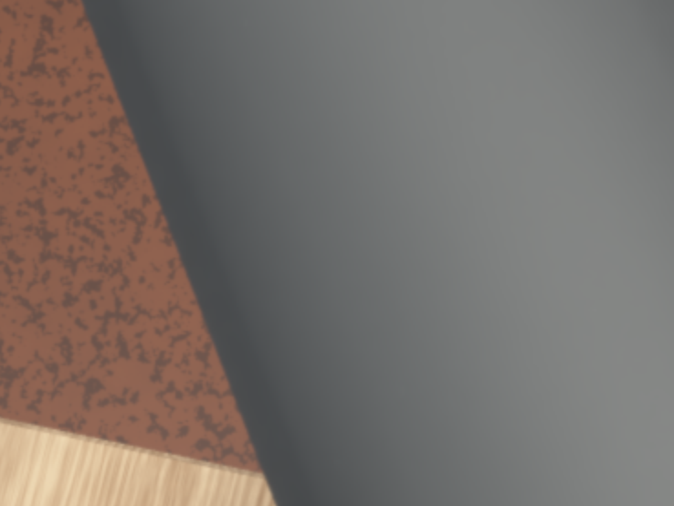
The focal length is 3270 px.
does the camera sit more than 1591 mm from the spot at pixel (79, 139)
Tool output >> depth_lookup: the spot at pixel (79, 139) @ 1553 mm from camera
No
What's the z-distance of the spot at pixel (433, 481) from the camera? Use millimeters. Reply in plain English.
That's 309 mm.
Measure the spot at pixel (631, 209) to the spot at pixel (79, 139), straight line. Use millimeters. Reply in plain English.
Straight line: 1244 mm.
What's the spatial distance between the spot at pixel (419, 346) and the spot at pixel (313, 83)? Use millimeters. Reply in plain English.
It comes to 35 mm.
